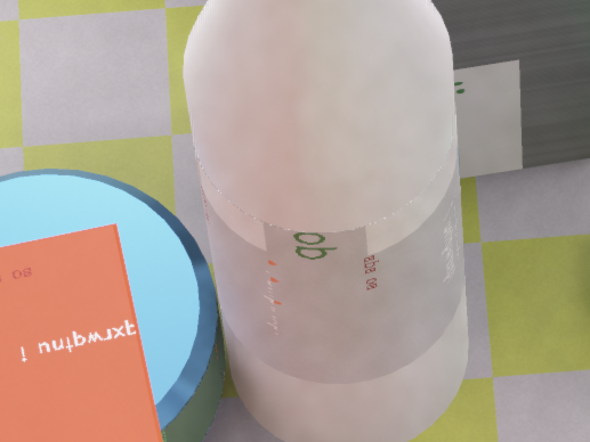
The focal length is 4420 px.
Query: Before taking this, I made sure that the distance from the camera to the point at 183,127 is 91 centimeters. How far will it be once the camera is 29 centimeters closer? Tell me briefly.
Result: That comes to 62 centimeters.
